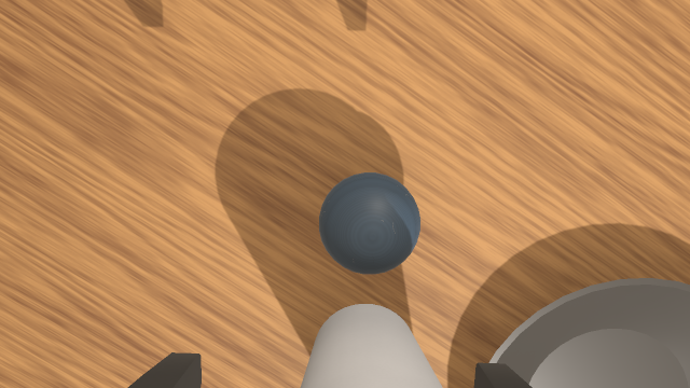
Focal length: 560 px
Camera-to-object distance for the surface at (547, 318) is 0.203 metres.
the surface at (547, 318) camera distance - 0.203 metres.
